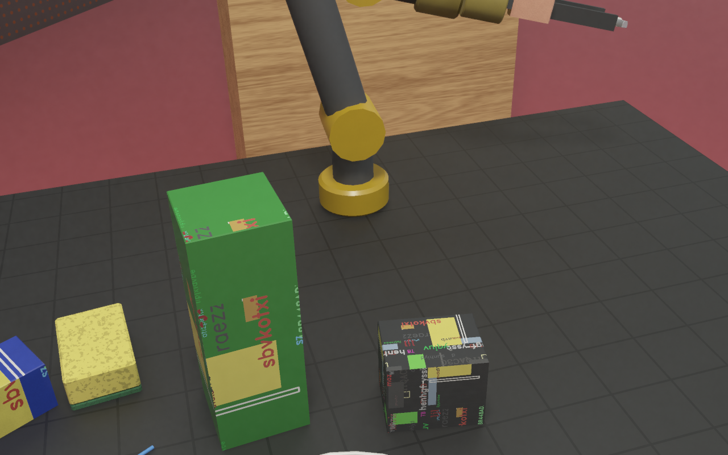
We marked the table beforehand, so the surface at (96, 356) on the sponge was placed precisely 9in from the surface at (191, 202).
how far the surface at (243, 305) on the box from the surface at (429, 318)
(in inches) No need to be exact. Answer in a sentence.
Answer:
The segment joining the surface at (243, 305) on the box and the surface at (429, 318) has a length of 8in.
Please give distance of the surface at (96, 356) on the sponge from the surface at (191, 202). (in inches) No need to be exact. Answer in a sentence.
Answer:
Going straight from the surface at (96, 356) on the sponge to the surface at (191, 202) covers 9in.
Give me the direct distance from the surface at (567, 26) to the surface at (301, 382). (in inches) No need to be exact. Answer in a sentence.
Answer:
Taking depth into account, the surface at (567, 26) and the surface at (301, 382) are 142in apart.
